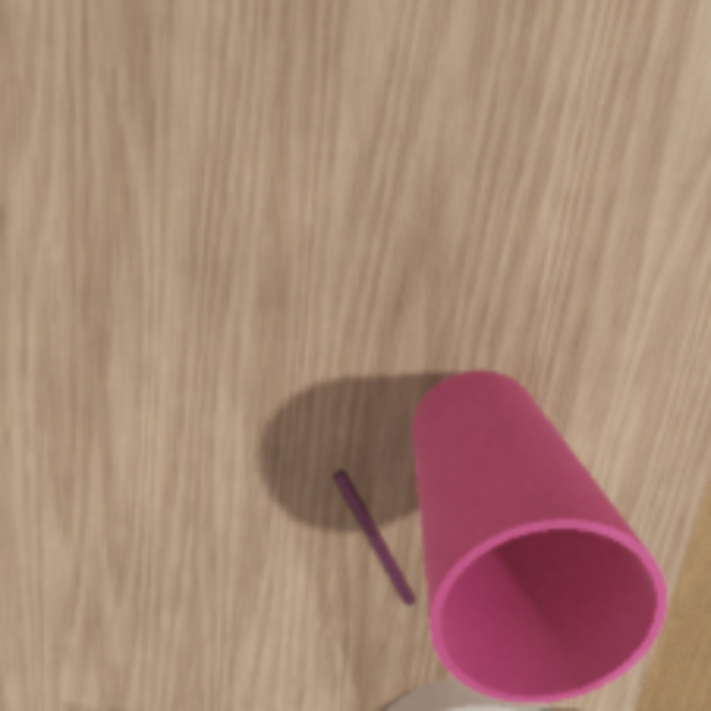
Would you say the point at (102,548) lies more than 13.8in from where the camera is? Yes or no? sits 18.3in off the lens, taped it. Yes
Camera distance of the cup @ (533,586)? 15.8in
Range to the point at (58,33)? 14in
